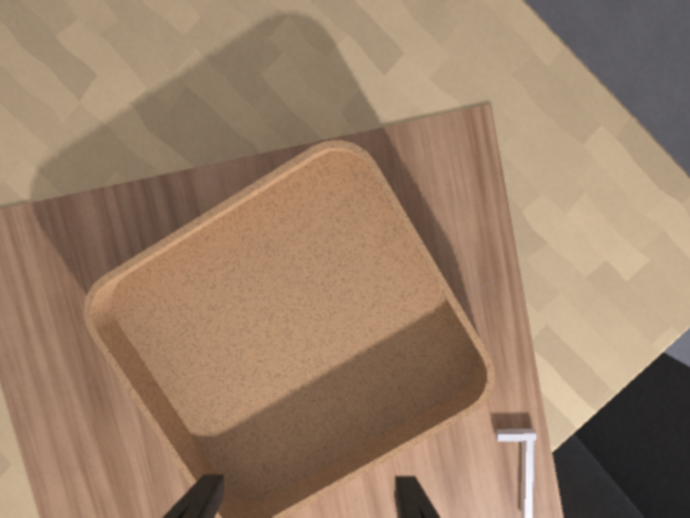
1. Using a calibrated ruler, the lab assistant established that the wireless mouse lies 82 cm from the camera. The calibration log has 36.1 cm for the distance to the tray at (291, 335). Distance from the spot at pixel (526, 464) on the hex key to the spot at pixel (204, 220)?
approximately 24.8 cm
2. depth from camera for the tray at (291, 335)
36.1 cm
